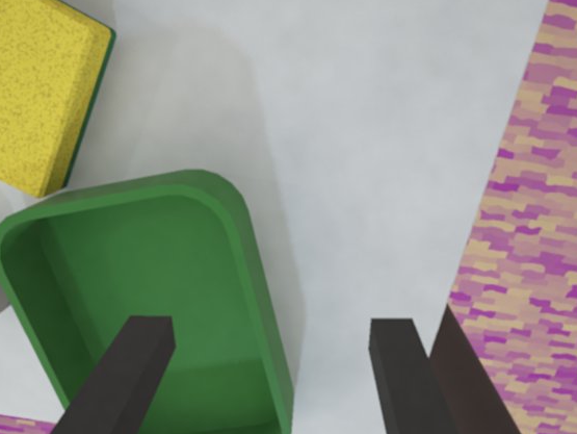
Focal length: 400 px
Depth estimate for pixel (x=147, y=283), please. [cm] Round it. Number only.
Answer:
29
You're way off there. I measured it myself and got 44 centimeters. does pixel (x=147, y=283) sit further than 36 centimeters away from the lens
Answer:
Yes
